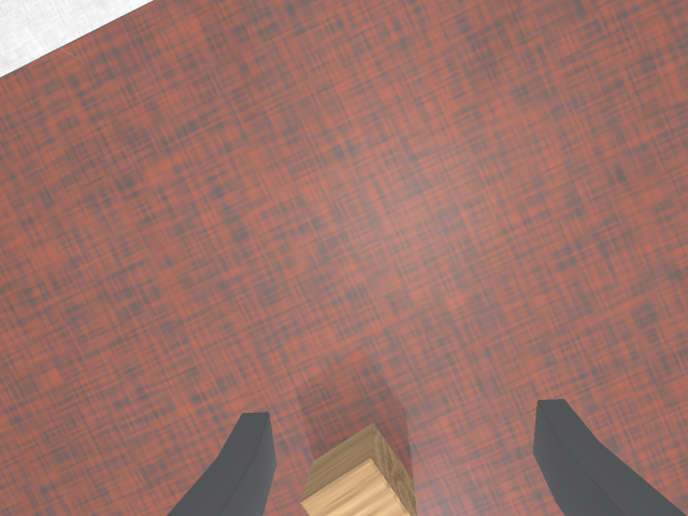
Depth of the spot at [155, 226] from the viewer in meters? It's about 0.254 m away.
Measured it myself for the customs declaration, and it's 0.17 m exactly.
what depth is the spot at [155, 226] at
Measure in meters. The answer is 0.17 m.
